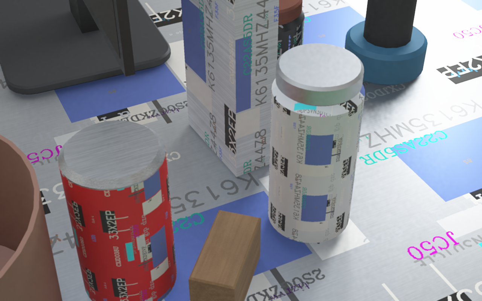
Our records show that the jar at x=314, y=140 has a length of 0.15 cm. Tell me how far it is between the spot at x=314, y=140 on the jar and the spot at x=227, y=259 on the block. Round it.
0.1 m
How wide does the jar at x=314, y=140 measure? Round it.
0.06 m
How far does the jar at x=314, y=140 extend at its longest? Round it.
About 0.15 m, going by the photo. Is 0.15 cm a typo?
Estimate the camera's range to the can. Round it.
0.43 m
